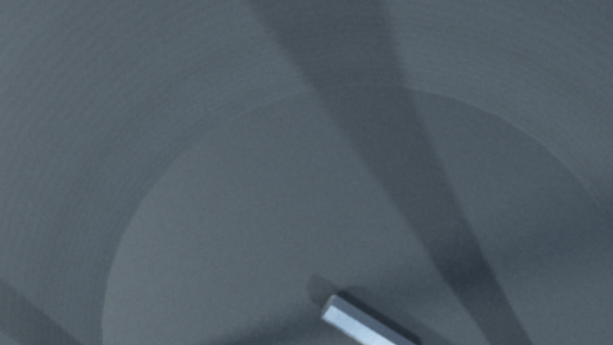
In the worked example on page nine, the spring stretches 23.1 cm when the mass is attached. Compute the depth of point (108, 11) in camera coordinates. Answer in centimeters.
approximately 14.3 cm
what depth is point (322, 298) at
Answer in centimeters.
approximately 16.4 cm
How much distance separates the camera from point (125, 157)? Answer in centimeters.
approximately 15.5 cm
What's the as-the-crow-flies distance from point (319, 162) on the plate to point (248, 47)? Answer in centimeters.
approximately 3.3 cm
